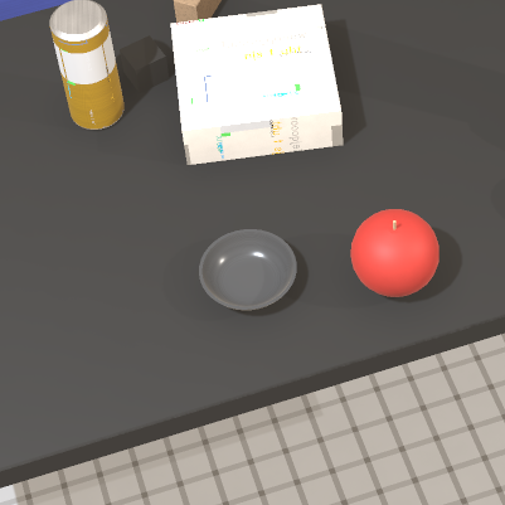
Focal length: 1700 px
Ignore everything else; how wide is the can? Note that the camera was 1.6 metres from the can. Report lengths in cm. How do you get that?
Depth ~ 160.0 cm, as given
Edges: (61, 69), (114, 59)
Span in the image = sqrt((114 - 61)**2 + (69 - 59)**2) = 54 px
Actual span = depth * span in the image / focal length = 160.0 * 54 / 1700 = 5.1 cm
